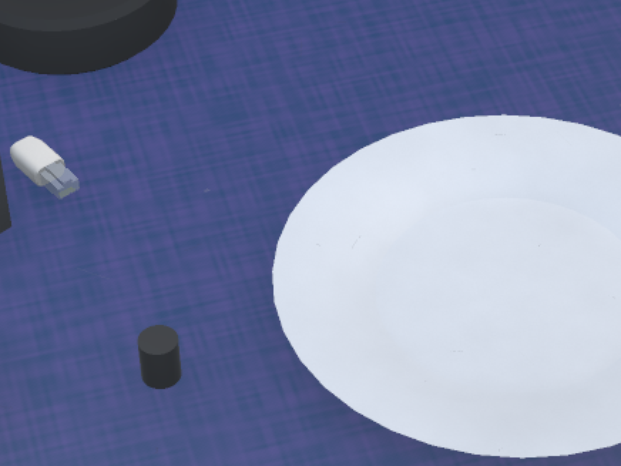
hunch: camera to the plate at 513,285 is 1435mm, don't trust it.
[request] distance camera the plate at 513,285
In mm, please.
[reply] 964
